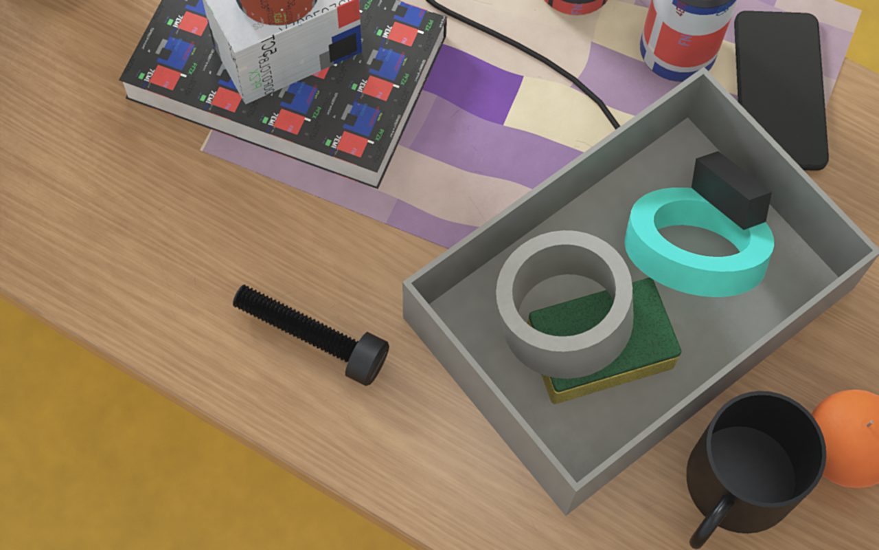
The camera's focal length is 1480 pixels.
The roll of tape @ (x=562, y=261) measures 9.7 cm across.
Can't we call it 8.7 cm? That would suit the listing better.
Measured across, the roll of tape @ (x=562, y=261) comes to 9.7 cm.
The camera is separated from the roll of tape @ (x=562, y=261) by 112.7 cm.
